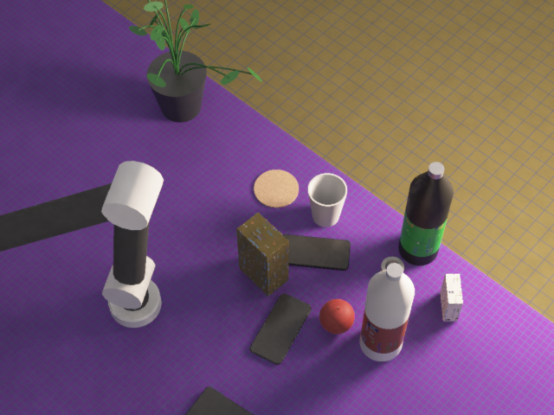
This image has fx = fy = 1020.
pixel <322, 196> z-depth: 2.27 metres
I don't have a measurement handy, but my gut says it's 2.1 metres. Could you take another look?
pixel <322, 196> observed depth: 2.27 metres
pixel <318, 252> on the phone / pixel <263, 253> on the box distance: 0.22 metres
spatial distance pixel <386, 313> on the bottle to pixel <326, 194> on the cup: 0.43 metres
